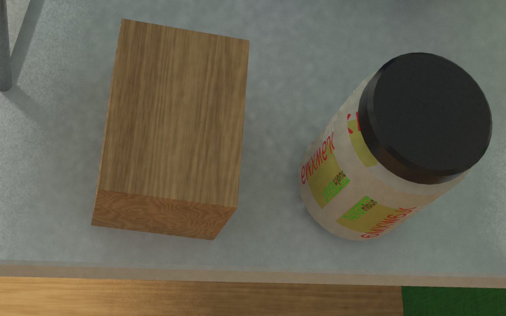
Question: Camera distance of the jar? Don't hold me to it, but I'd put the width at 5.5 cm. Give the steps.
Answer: True size ≈ 6.0 cm
Endpoints: (352, 93), (432, 201)
Size in pixels = √((432 - 352)² + (201 - 93)²) = 134 px
Focal length ≈ 840 px
Distance = focal length × true size / size in pixels = 840 × 6.0 / 134 = 37.6 cm
